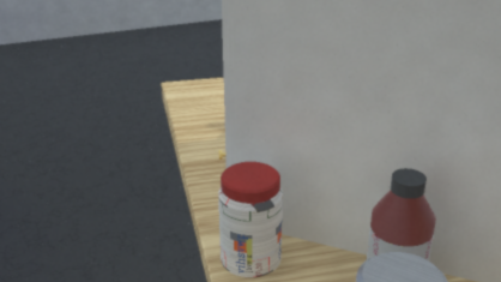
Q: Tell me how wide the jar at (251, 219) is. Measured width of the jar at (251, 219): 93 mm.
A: 93 mm.
